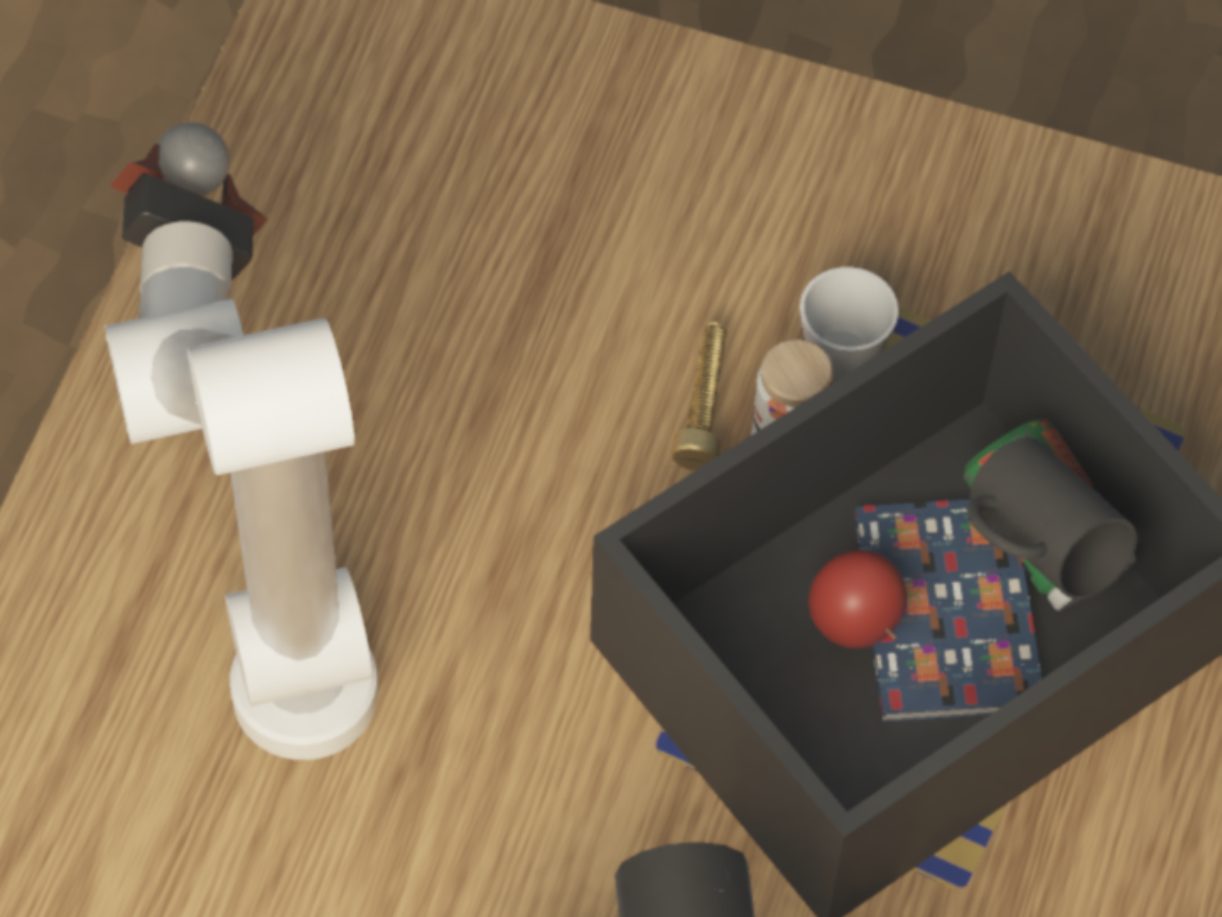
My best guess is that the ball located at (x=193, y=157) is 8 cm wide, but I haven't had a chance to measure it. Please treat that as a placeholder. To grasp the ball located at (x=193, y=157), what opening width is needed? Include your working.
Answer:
Distance ≈ 265.3 cm
Endpoints: (159, 158), (228, 158)
Size in the image = 228 − 159 = 69 px
Focal length ≈ 3560 px
Real size = distance × size in the image ÷ focal length = 265.3 × 69 ÷ 3560 = 5.1 cm
